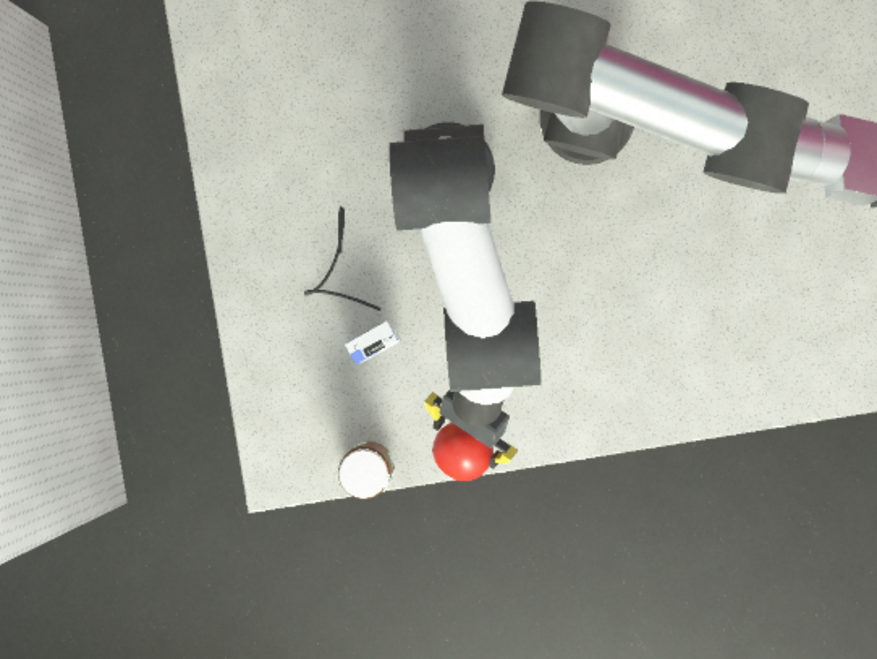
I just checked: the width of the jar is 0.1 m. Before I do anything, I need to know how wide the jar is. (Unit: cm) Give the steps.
True span = 10.0 cm (your figure)
Answer: 10.0 cm
